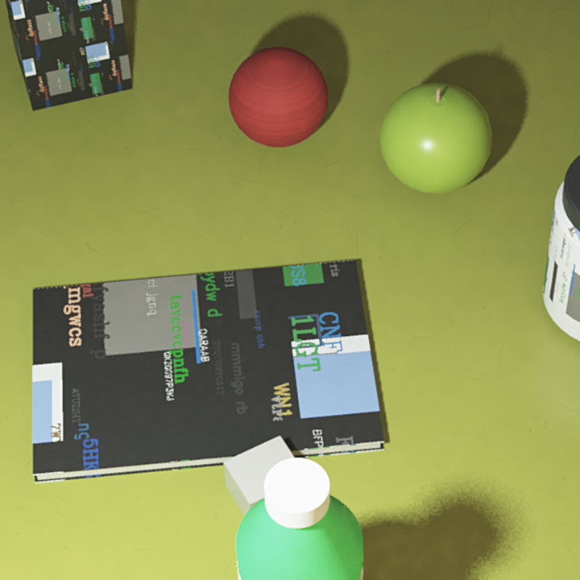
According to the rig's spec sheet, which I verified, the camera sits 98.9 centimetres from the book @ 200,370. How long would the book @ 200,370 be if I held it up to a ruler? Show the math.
Distance from the camera: about 98.9 cm (your figure)
Endpoints: (33, 386), (369, 354)
Apparent size = sqrt((369 - 33)^2 + (386 - 354)^2) = 338 px
Focal length: about 1710 px
True size = distance from the camera * apparent size / focal length = 98.9 * 338 / 1710 = 19.5 cm
